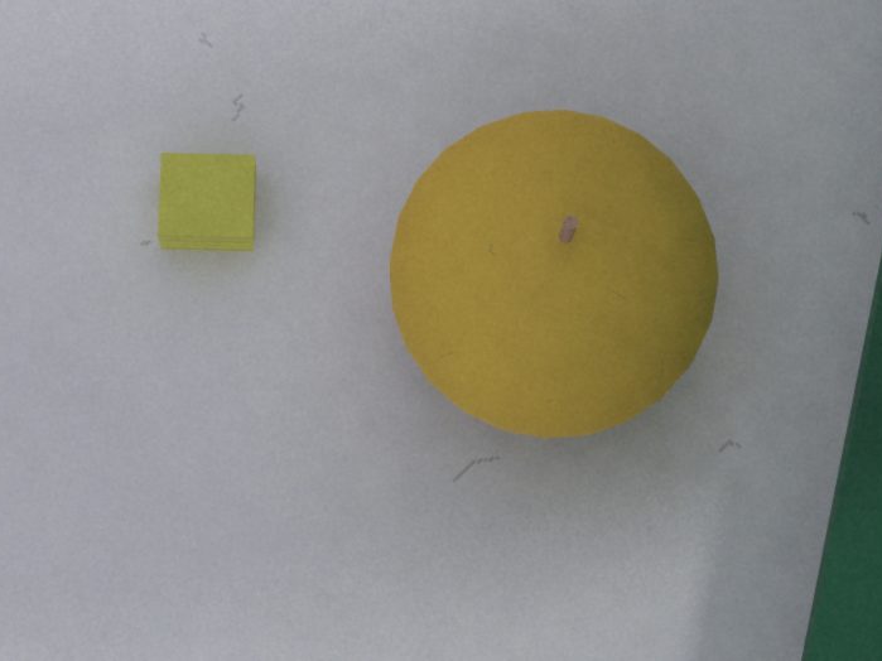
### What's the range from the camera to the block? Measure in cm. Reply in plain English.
Its depth is about 56 cm.

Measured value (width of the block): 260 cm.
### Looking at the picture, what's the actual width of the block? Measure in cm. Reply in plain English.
It looks closer to 1.9 cm, so I'd double-check that 260 cm.

